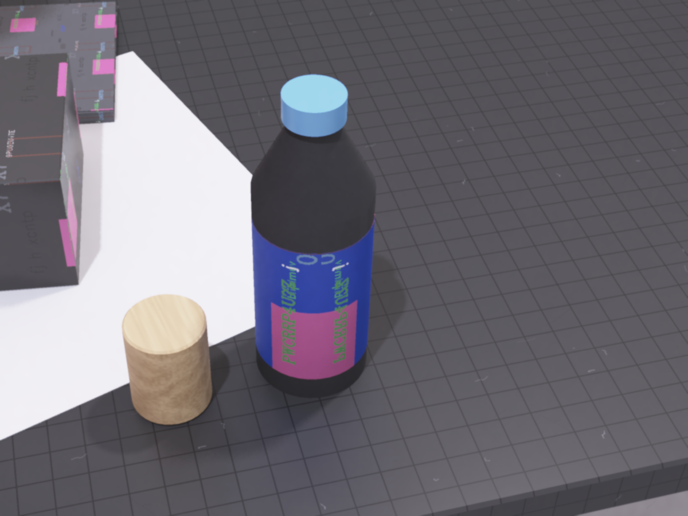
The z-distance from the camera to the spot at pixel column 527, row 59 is 87 centimetres.
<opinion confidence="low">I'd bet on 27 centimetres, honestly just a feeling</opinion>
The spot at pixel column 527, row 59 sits 87 centimetres from the camera.
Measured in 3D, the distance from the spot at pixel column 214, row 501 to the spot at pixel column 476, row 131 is 35 centimetres.
